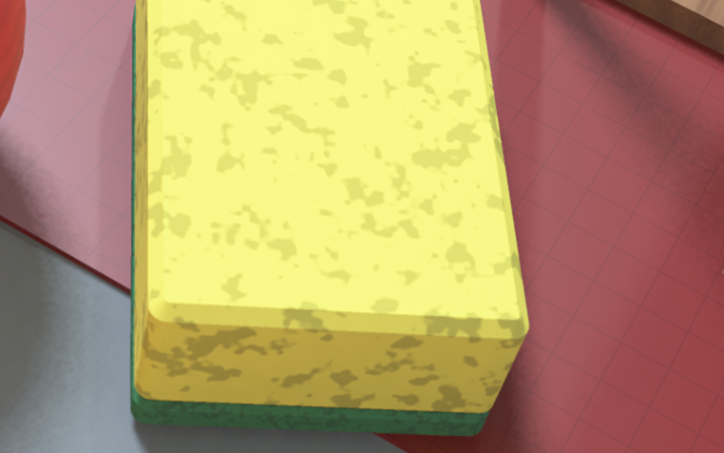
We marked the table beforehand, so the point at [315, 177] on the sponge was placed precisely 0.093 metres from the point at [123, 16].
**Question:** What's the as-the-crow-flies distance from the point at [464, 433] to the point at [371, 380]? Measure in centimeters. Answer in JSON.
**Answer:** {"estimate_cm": 2.9}

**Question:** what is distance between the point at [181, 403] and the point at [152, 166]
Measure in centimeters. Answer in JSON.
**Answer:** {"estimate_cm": 4.7}

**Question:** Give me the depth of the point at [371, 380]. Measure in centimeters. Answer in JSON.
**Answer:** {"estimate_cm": 35.2}

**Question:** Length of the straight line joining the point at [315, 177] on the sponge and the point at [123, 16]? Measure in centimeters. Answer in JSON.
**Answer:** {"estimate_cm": 9.3}

